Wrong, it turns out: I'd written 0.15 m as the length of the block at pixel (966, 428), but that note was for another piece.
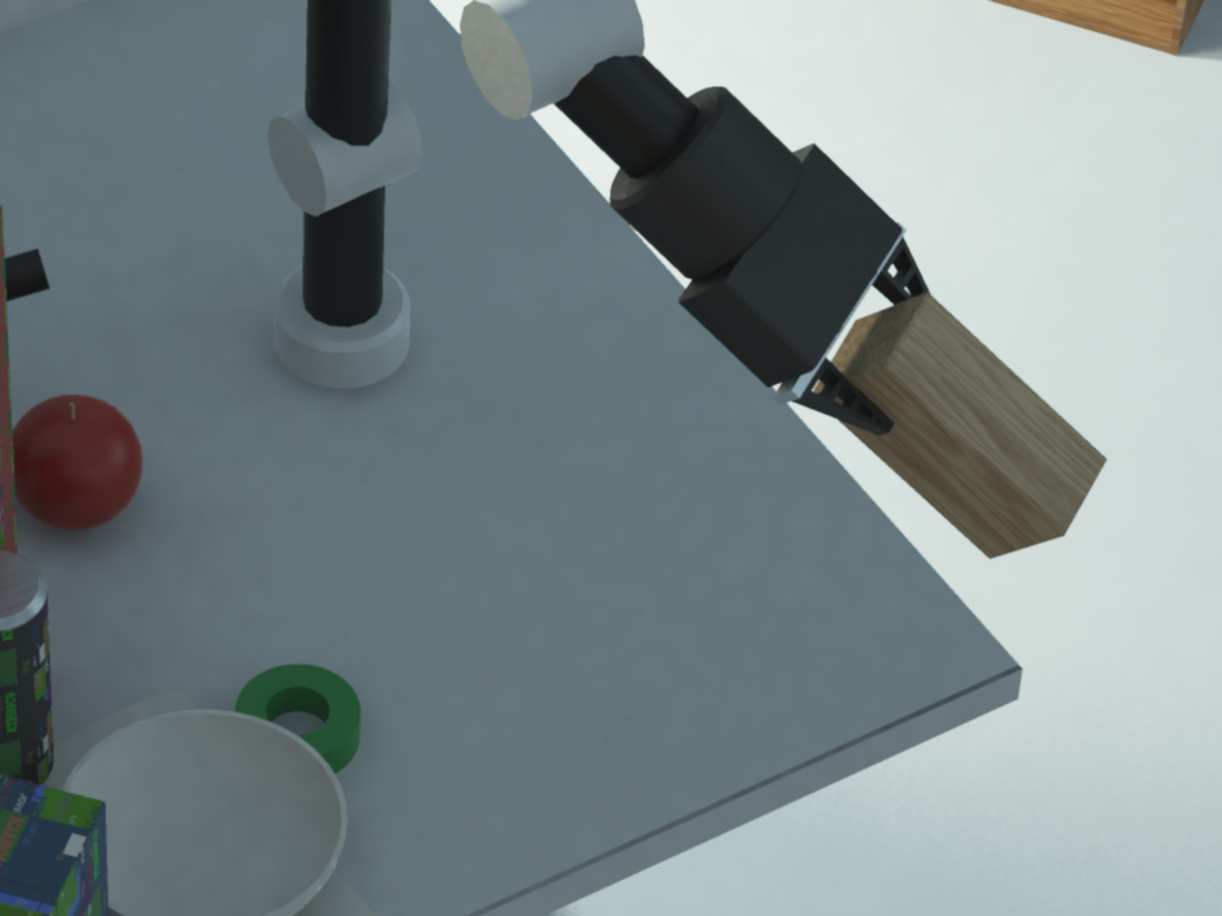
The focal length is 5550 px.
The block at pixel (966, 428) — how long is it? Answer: 0.13 m.
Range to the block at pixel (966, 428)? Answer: 2.45 m.
